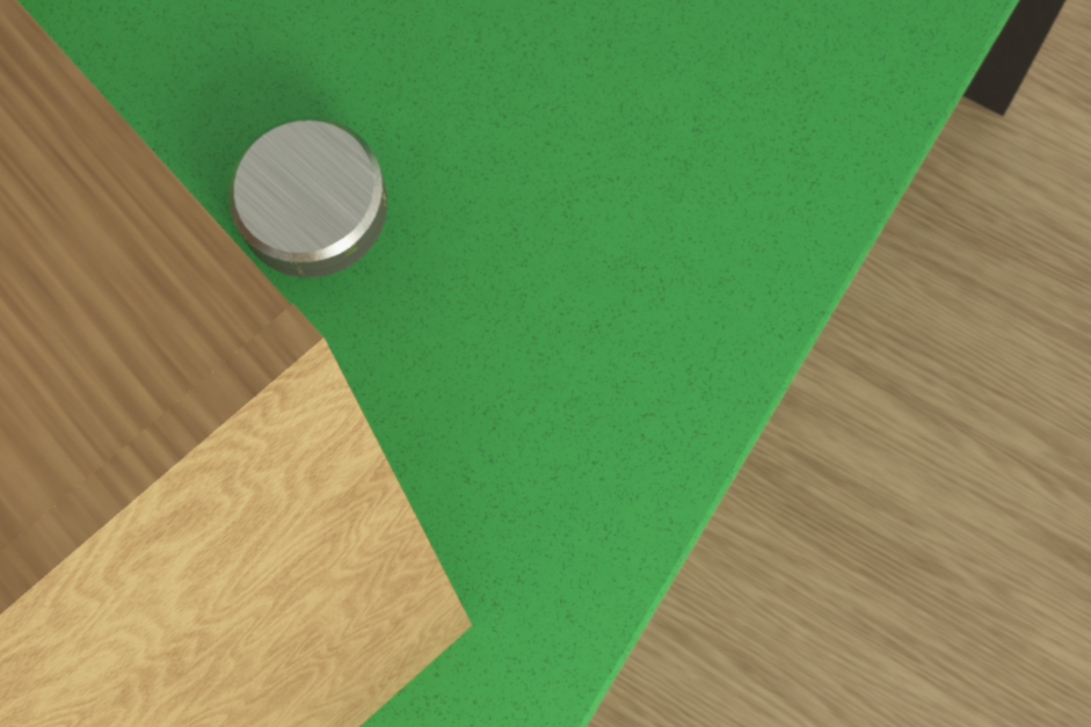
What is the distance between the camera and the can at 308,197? 97.2cm
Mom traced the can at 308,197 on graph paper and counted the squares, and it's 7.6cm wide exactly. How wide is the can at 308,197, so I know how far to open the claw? 7.6cm
